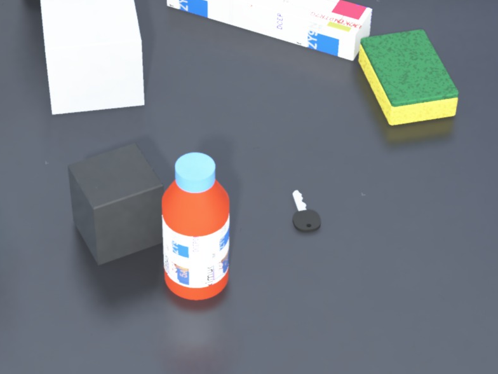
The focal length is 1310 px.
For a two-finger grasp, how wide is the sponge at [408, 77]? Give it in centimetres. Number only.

6.9

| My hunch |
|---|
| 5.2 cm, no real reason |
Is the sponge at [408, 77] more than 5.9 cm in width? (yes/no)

yes

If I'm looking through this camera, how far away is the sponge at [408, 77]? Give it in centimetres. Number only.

119.6

